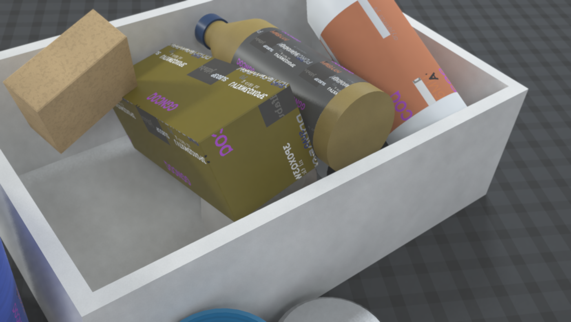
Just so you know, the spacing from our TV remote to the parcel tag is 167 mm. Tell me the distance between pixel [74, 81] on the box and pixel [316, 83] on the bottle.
166 mm.
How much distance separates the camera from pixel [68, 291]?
333 mm.
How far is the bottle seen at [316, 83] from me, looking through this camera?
447 mm.
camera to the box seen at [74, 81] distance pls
429 mm.
